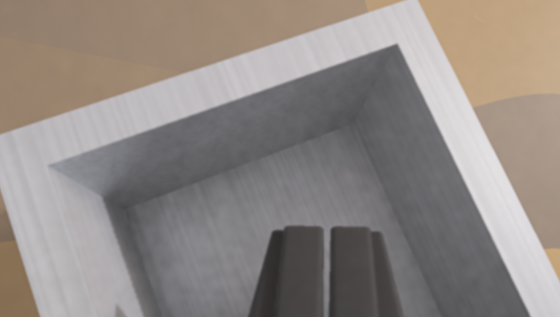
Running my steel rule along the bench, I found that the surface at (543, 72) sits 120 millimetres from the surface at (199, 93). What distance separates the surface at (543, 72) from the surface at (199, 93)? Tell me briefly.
From what you told me, 120 millimetres.

